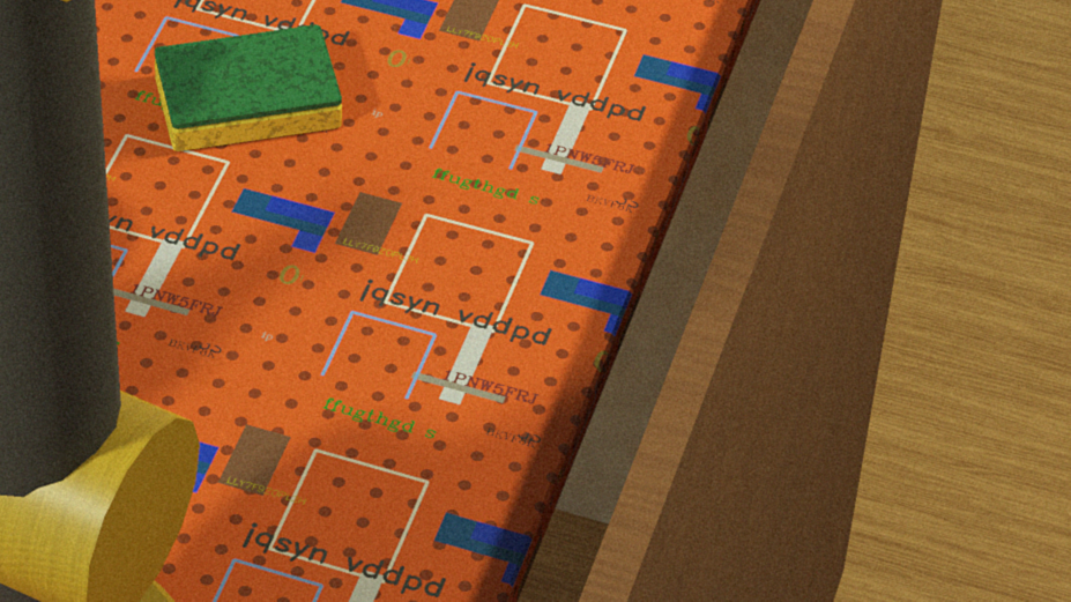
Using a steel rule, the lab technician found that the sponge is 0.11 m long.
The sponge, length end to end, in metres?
0.11 m.

